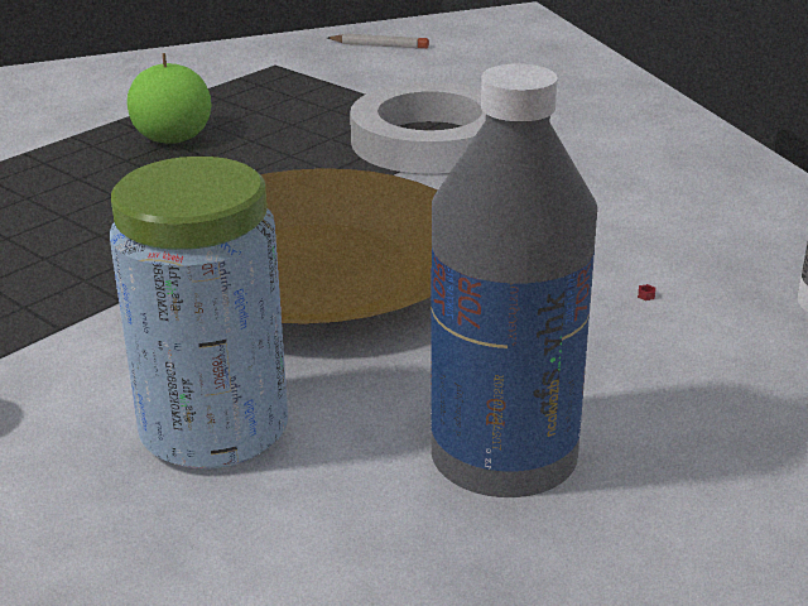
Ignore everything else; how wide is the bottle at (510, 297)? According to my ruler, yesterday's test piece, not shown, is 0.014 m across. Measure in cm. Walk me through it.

Distance ≈ 51.9 cm
Endpoints: (431, 280), (590, 281)
Size in the image = sqrt((590 - 431)^2 + (281 - 280)^2) = 159 px
Focal length ≈ 1230 px
Physical size = distance * size in the image / focal length = 51.9 * 159 / 1230 = 6.7 cm
